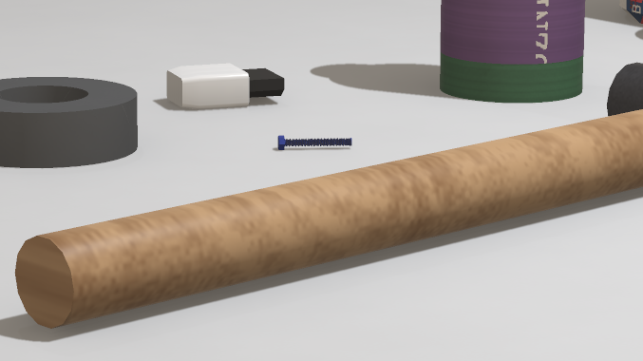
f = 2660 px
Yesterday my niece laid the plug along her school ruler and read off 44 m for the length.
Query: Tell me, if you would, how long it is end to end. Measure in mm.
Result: I think there's been a mix-up: it looks like 44 millimetres, not 44 m.
